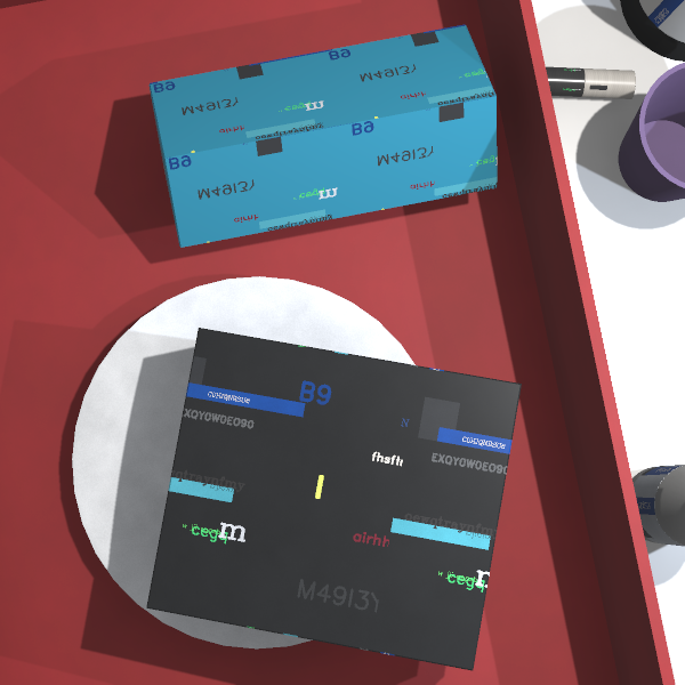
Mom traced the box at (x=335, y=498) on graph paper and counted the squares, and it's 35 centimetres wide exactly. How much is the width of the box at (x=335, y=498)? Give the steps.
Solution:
Physical span = 35.0 cm (given)
So the width is 35.0 cm.
